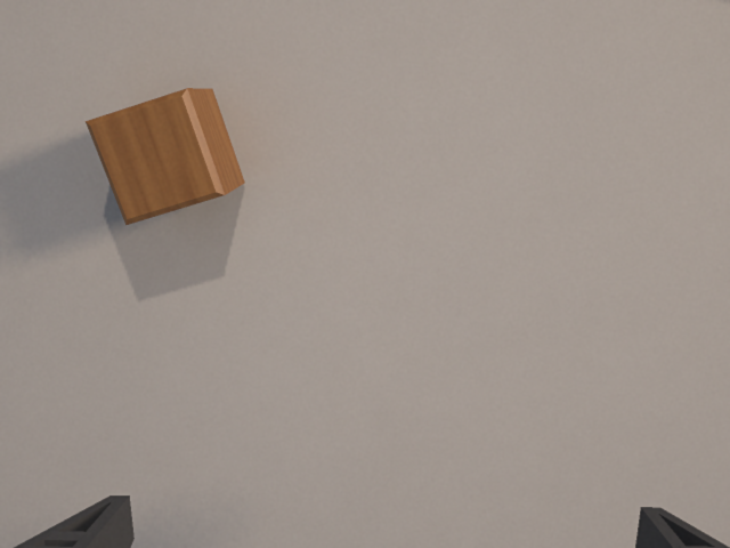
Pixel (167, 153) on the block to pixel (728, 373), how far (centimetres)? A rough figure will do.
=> approximately 14 cm
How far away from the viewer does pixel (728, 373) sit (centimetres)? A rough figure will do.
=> approximately 17 cm
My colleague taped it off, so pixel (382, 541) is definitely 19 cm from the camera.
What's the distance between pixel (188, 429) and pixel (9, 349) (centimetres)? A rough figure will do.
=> approximately 5 cm
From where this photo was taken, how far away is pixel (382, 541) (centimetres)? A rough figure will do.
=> 19 cm
